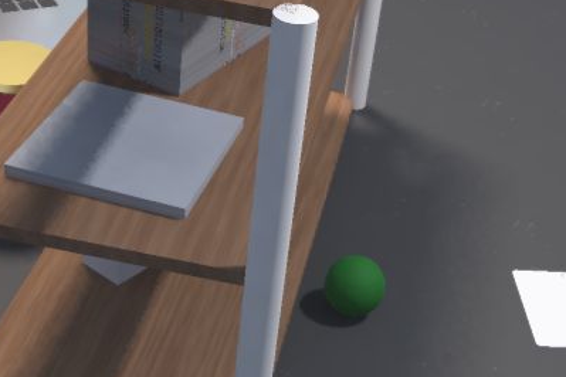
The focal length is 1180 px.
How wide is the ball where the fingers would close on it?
41mm
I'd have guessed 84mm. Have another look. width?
41mm
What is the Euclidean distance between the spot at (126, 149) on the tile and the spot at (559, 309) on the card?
362mm
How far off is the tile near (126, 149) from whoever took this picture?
671mm
